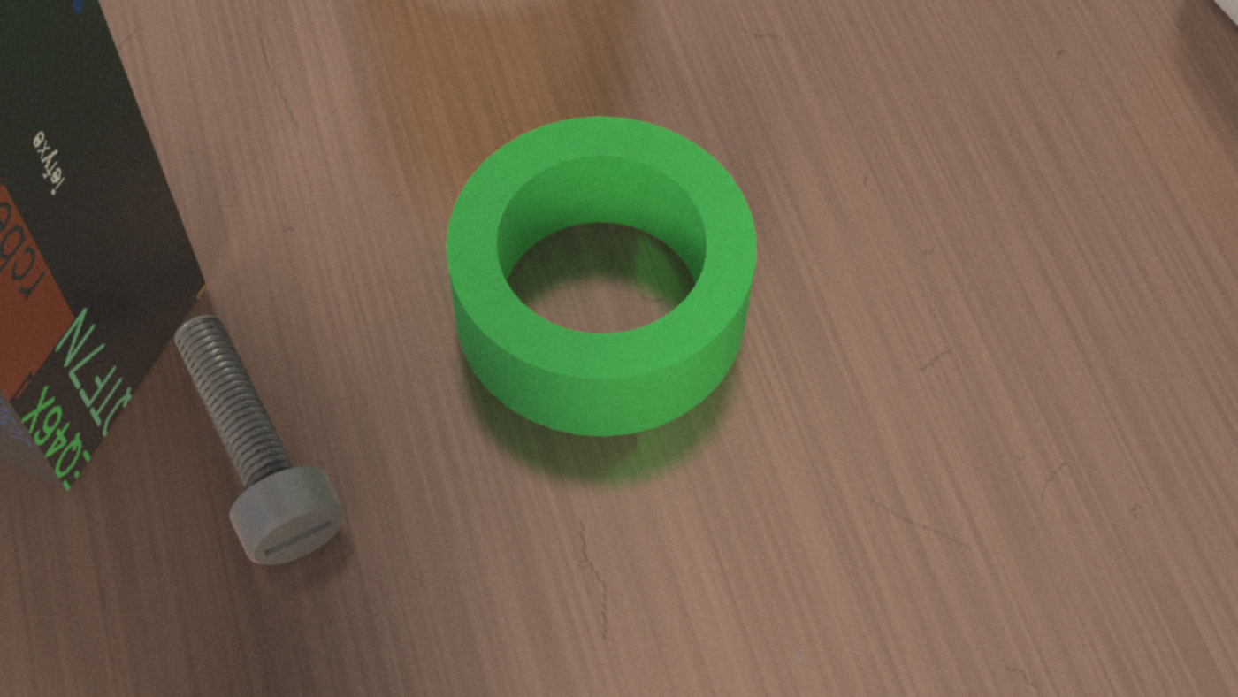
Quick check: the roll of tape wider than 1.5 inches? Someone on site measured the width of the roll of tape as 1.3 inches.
Nope.
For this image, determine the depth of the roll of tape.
Around 7.8 inches.
